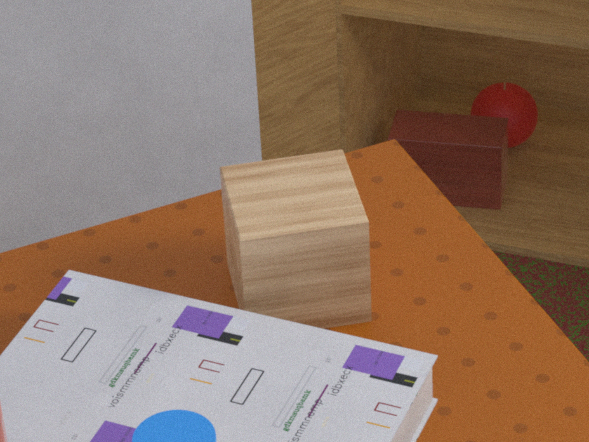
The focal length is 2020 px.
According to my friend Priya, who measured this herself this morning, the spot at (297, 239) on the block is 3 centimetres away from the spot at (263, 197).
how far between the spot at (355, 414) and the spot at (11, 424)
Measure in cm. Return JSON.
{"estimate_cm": 14.1}
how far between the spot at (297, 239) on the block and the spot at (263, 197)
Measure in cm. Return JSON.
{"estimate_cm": 3}
